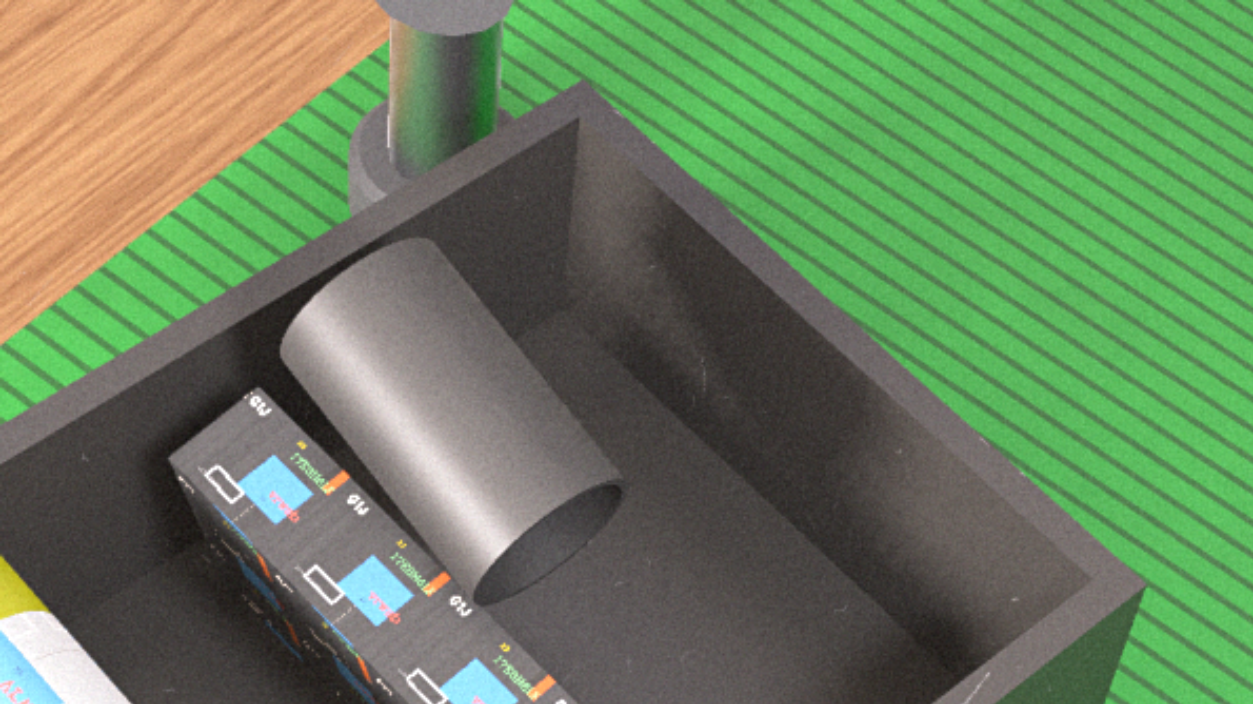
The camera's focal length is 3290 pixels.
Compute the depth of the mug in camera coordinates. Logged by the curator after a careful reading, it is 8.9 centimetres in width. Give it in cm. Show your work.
Physical size ≈ 8.9 cm (from the question)
Endpoints: (377, 478), (527, 358)
Apparent size = √((527 − 377)² + (478 − 358)²) = 192 px
Distance = focal length × physical size / apparent size = 3290 × 8.9 / 192 = 152.5 cm
